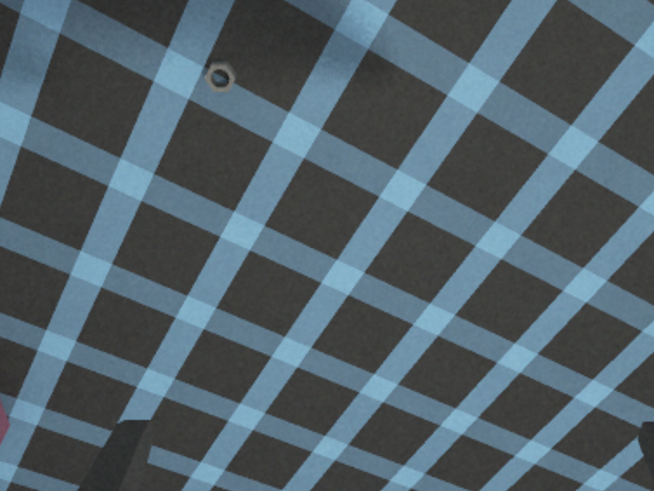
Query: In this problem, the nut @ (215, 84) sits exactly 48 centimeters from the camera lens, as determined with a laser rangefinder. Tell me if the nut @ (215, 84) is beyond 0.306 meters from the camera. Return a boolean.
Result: true
